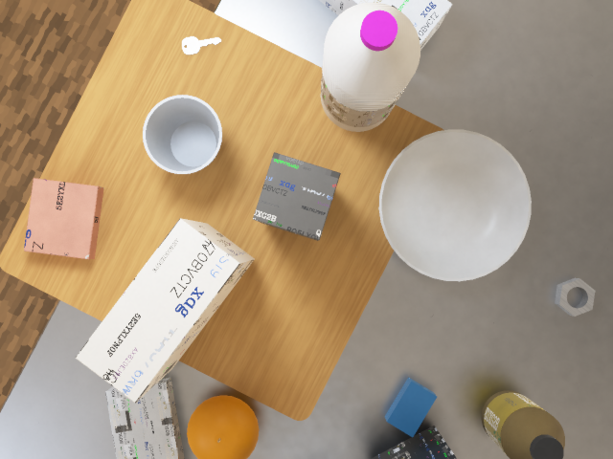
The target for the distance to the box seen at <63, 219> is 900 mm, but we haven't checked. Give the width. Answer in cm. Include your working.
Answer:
Distance ≈ 97.7 cm
Opposite edges: (29, 214), (98, 223)
Span in pixels = √((98 − 29)² + (223 − 214)²) = 70 px
Focal length ≈ 850 px
True span = distance × span in pixels / focal length = 97.7 × 70 / 850 = 8.0 cm
